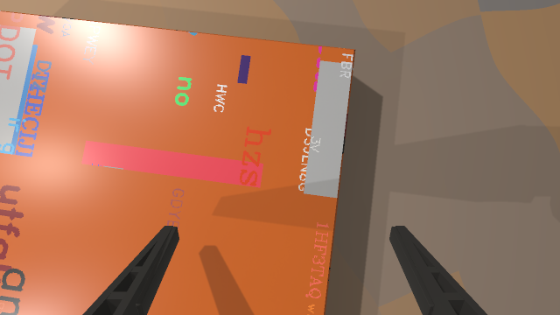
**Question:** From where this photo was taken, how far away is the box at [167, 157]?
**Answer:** around 144 mm

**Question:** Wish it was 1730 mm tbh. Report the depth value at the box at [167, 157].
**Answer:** around 144 mm

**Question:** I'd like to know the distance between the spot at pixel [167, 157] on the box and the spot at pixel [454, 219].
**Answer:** around 146 mm

